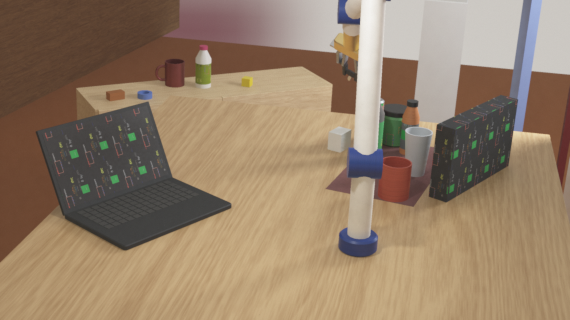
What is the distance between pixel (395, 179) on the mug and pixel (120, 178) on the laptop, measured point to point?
64 centimetres

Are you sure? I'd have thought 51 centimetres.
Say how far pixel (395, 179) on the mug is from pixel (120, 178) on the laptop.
64 centimetres

